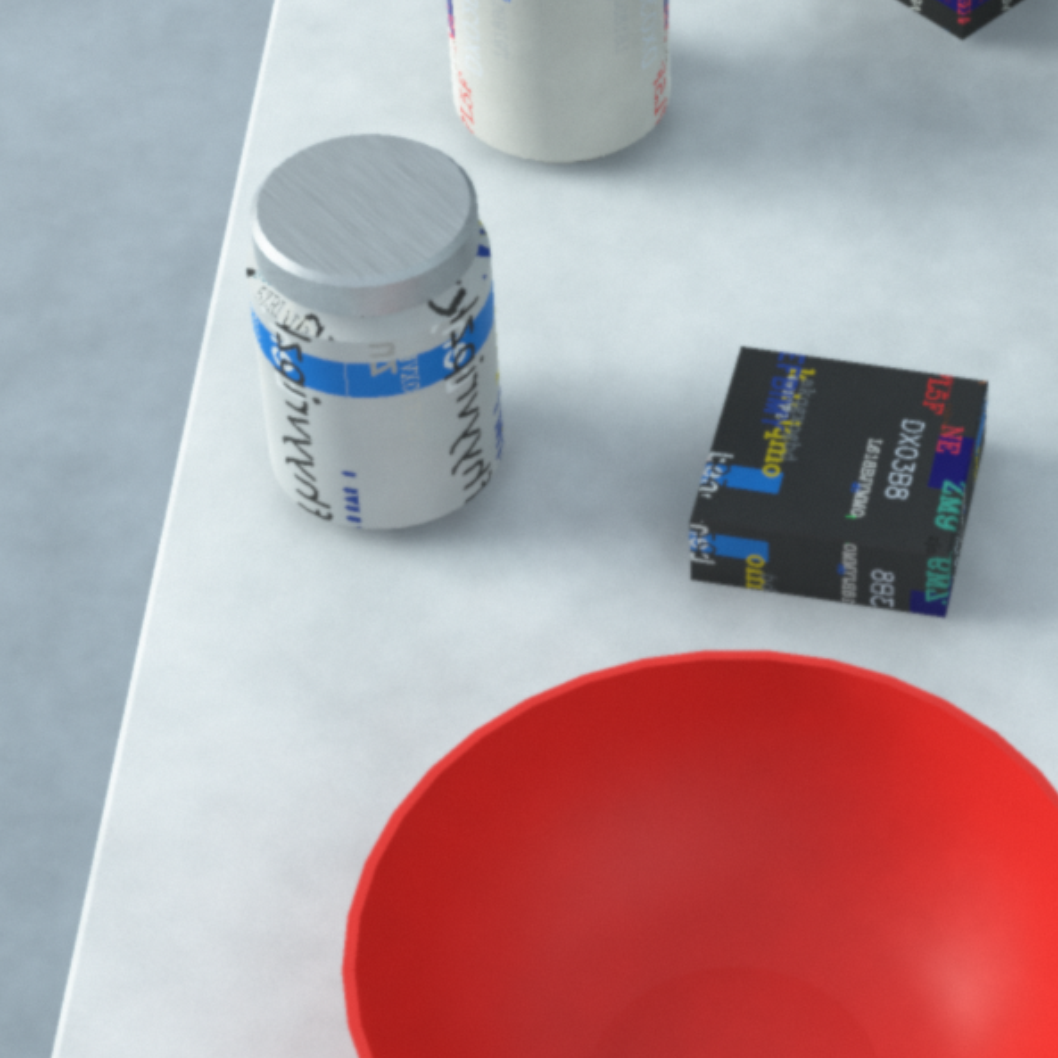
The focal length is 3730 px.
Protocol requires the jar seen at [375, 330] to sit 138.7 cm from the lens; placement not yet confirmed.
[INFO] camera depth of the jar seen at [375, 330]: 100.4 cm
